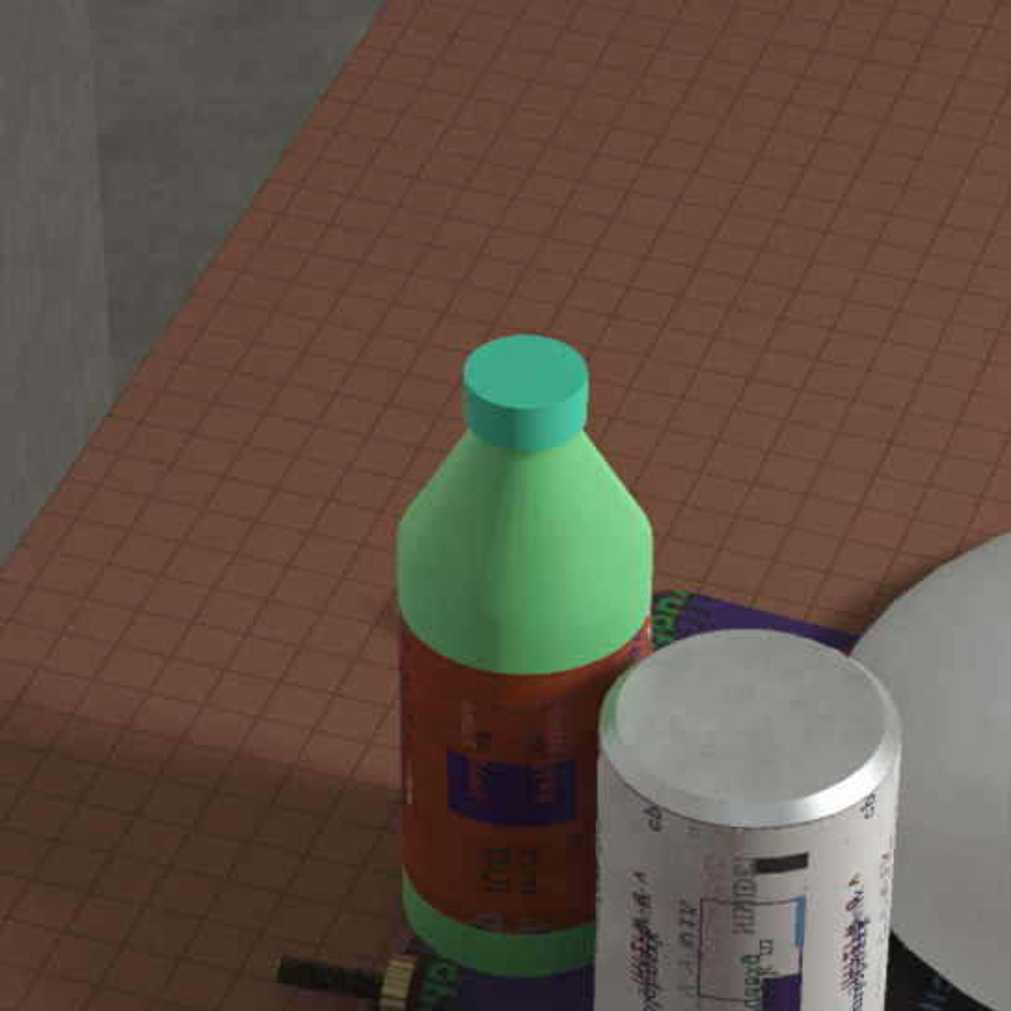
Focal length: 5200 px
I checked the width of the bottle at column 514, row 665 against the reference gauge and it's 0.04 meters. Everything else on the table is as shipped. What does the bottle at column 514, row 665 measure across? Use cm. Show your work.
Actual size ≈ 4.0 cm (given)
There's nothing to calculate: the width is 4.0 cm.
